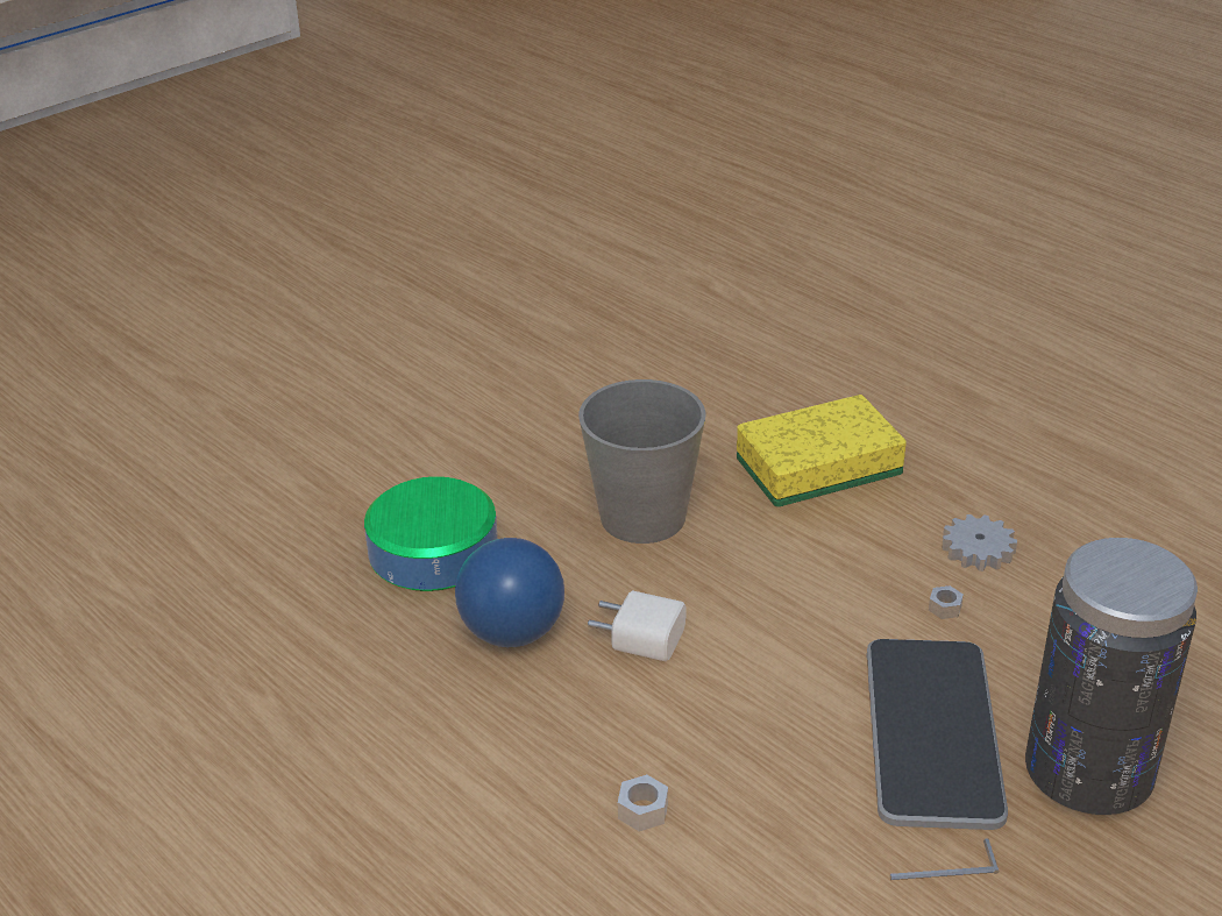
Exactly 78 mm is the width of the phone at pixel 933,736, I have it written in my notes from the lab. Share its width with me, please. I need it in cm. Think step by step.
Physical size = 7.8 cm (as stated)
No estimate is needed, so the answer is 7.8 cm.
